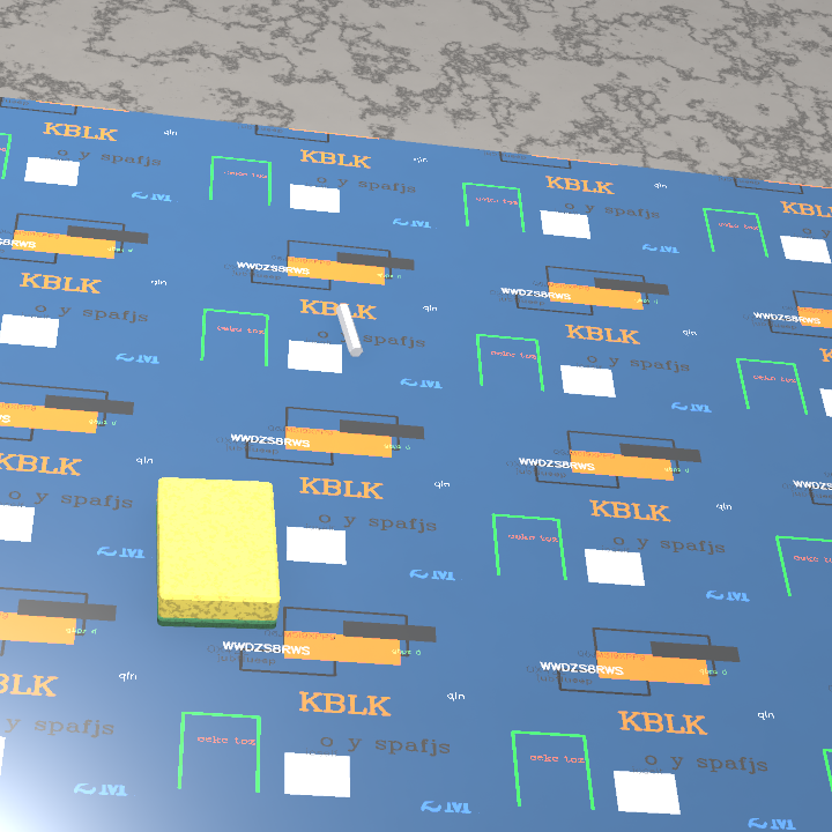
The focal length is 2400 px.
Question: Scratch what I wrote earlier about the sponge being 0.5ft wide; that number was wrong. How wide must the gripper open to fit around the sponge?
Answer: 0.2ft

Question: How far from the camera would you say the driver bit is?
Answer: 5.3ft

